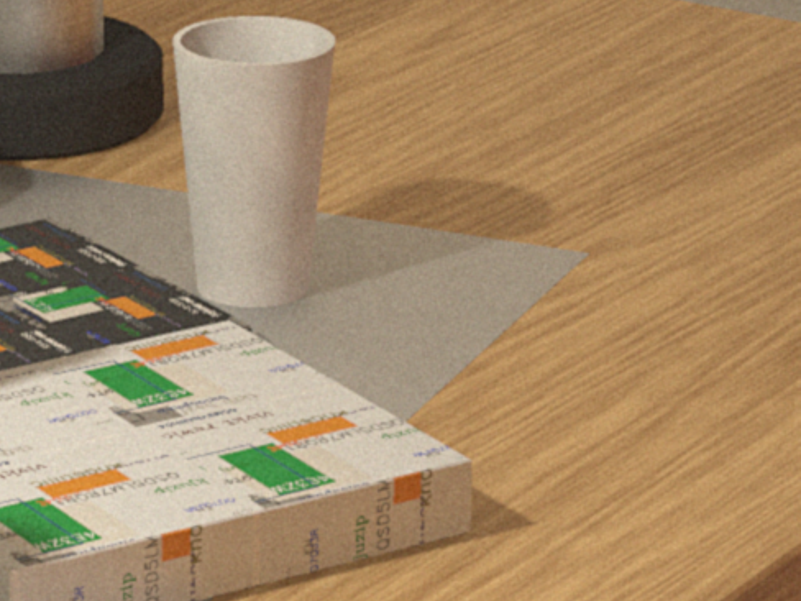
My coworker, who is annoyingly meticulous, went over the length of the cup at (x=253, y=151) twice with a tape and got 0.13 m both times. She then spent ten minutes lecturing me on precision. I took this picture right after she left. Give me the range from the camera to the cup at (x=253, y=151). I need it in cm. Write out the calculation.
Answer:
Physical size = 13.0 cm (from the question)
Opposite edges: (253, 17), (253, 306)
Size in the image = 306 − 17 = 289 px
Focal length ≈ 4530 px
Distance from the camera = focal length × physical size ÷ size in the image = 4530 × 13.0 ÷ 289 = 203.8 cm
